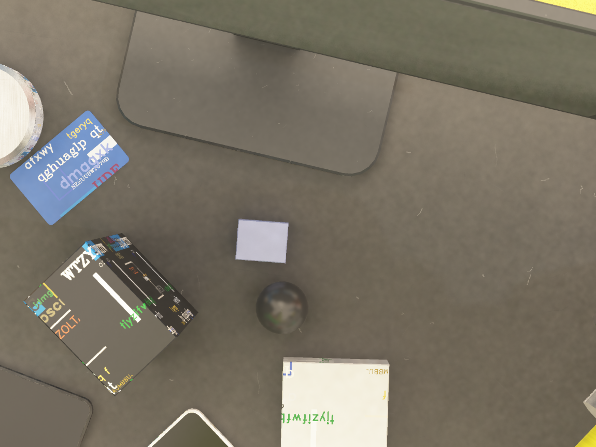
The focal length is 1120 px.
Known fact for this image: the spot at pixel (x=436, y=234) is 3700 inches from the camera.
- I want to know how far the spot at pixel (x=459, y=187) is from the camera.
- Roughly 36.3 inches.
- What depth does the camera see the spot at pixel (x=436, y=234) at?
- That 3700 inches doesn't fit this picture. I'd estimate 36.3 inches.
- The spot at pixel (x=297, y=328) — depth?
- It's 35.3 inches away.
